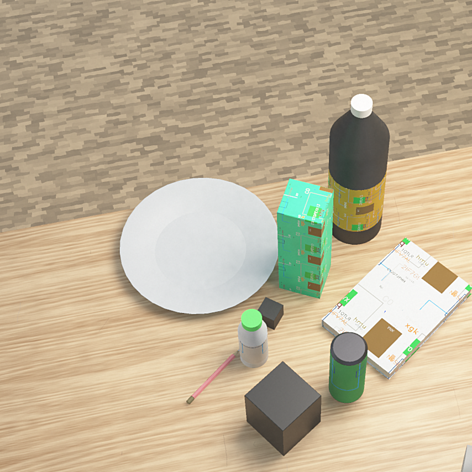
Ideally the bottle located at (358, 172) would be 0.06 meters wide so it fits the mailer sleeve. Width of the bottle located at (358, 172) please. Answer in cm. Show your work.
Depth ≈ 189.2 cm
Edges: (328, 168), (386, 170)
Size in the image = sqrt((386 - 328)^2 + (170 - 168)^2) = 58 px
Focal length ≈ 1280 px
Actual size = depth * size in the image / focal length = 189.2 * 58 / 1280 = 8.6 cm
